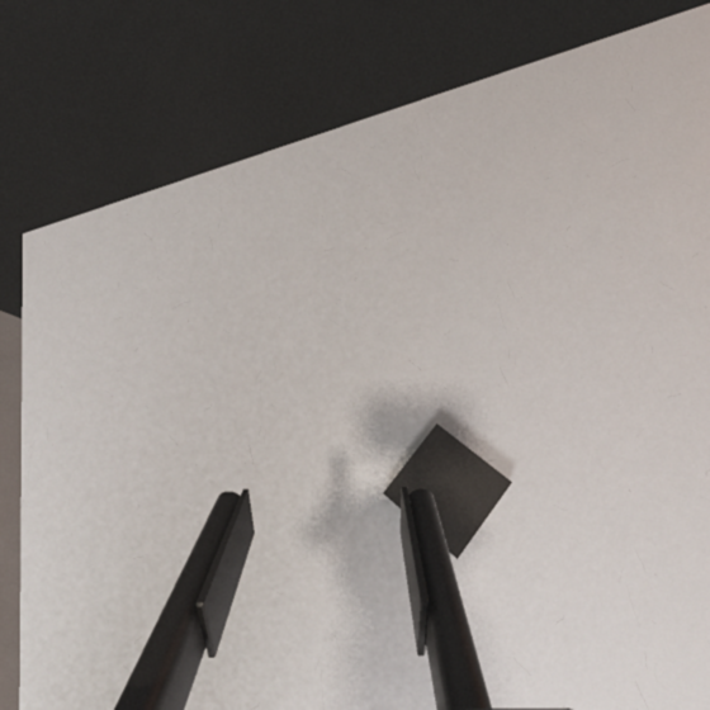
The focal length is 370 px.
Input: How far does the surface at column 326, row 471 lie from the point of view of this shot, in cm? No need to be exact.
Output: 30
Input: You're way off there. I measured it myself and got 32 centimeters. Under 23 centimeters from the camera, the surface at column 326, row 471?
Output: no
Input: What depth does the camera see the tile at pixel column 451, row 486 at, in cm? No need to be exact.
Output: 30
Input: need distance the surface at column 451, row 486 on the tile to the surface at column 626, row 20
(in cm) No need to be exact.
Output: 182
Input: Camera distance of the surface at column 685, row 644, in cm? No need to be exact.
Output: 26
